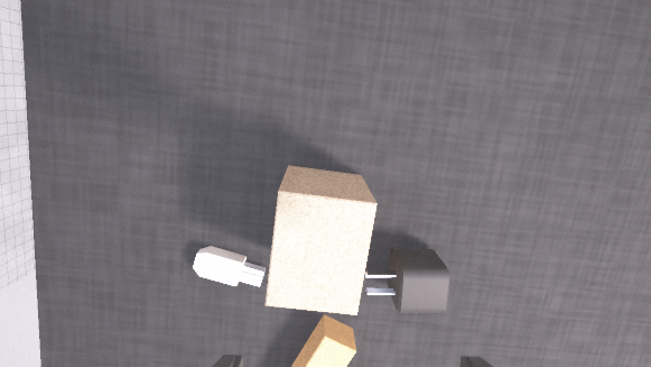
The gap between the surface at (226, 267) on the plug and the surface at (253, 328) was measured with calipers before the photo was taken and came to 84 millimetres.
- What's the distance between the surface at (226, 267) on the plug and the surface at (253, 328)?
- 84 millimetres.
